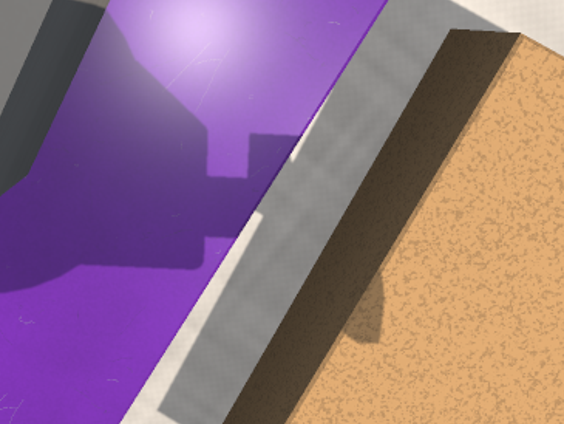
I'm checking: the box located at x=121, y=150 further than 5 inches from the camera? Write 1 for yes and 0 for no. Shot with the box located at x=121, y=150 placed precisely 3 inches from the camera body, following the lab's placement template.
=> 0
